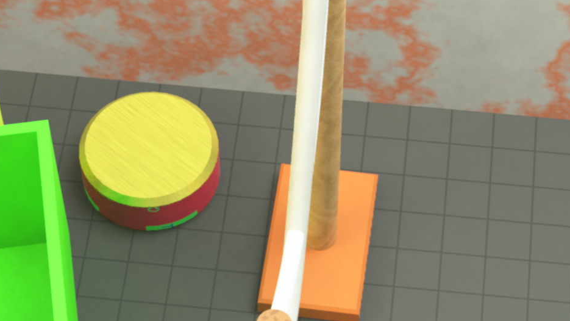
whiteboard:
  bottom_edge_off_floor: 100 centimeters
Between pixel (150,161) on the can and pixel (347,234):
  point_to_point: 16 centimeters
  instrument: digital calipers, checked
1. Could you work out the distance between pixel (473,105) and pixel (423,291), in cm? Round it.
About 74 centimeters
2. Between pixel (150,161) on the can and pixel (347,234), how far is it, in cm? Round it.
16 centimeters
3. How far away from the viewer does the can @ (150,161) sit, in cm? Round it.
About 144 centimeters
